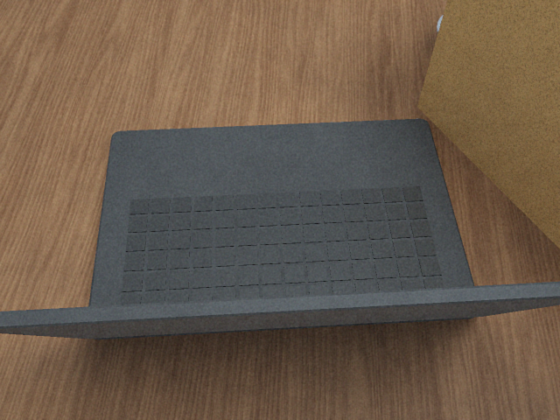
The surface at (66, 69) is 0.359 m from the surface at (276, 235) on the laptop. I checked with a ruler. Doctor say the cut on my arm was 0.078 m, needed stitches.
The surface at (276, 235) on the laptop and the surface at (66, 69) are 0.359 m apart.
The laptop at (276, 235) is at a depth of 0.567 m.
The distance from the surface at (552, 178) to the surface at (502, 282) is 0.108 m.
